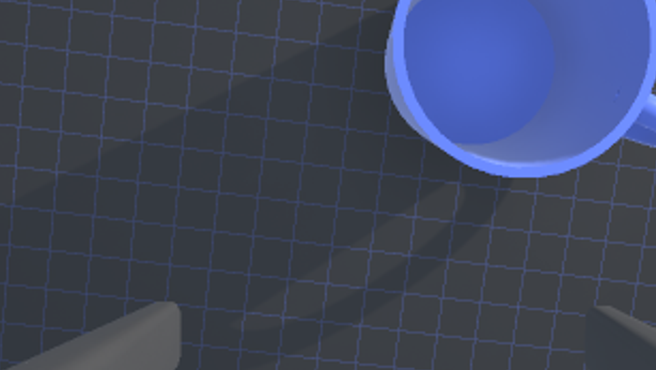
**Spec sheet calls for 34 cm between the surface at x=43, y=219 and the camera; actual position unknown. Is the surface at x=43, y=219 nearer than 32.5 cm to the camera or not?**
yes

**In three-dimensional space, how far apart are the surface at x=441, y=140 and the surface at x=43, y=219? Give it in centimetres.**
18.8

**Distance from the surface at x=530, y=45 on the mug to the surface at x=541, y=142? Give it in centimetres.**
6

